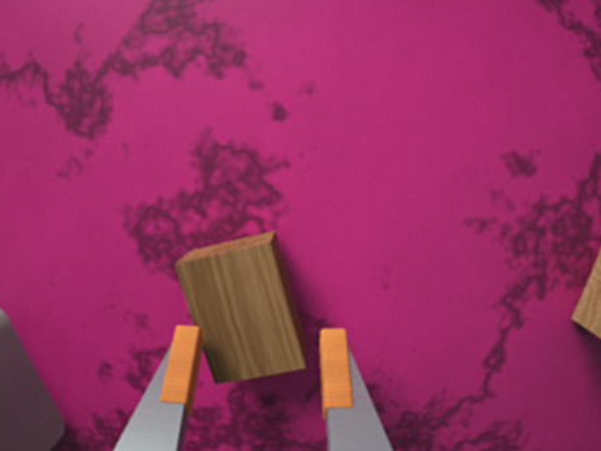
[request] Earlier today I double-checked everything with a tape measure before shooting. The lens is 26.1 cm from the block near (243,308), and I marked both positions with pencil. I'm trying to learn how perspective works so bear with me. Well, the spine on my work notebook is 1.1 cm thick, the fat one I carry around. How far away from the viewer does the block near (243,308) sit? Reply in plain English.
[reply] The camera is separated from the block near (243,308) by 26.1 cm.
